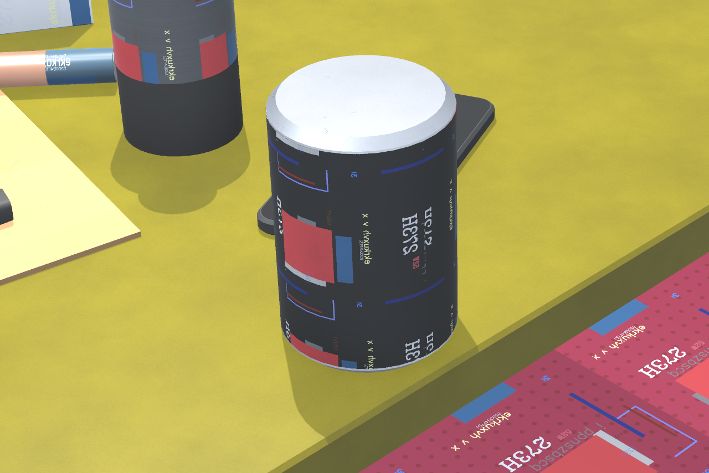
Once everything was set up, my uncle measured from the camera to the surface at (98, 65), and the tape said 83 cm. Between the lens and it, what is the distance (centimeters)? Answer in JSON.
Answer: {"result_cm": 83}
